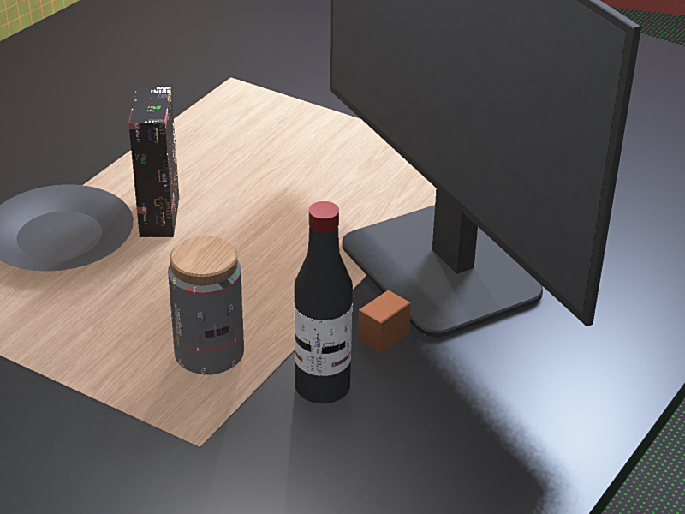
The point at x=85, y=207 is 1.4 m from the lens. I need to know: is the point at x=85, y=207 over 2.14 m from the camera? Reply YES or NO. NO.
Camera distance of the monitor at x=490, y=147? 1.18 m.
